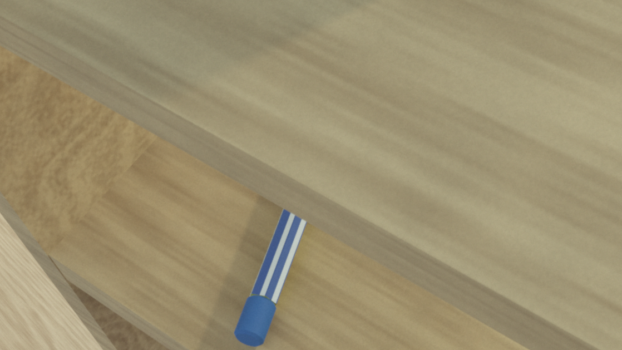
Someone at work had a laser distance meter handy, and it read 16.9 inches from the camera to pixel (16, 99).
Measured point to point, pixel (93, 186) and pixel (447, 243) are 9.6 inches apart.
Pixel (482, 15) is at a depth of 10.6 inches.
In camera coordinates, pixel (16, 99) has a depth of 16.9 inches.
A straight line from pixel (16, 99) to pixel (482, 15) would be 7.8 inches long.
